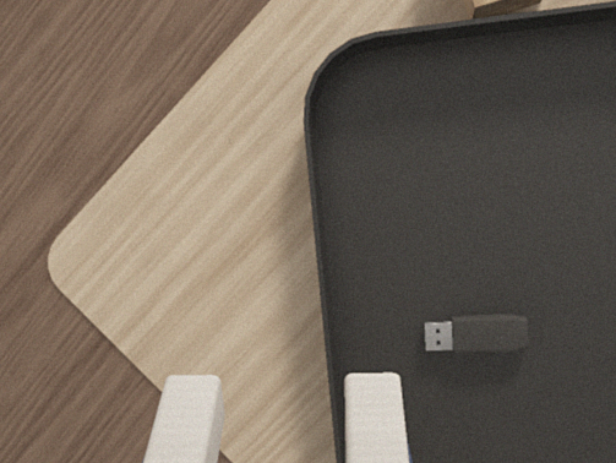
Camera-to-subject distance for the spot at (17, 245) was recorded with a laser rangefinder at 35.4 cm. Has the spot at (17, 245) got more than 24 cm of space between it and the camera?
Yes

